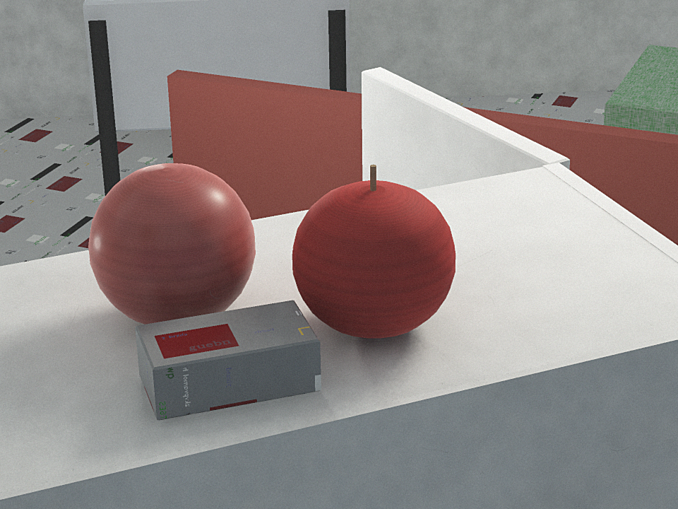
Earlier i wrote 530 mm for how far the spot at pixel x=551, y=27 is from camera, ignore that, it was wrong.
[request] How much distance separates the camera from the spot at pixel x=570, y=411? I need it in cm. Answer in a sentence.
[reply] That's 56.9 cm.
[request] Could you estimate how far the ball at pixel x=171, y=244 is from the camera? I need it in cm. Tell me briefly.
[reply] 54.9 cm, roughly.
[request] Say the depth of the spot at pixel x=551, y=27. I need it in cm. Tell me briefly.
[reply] 423.7 cm.
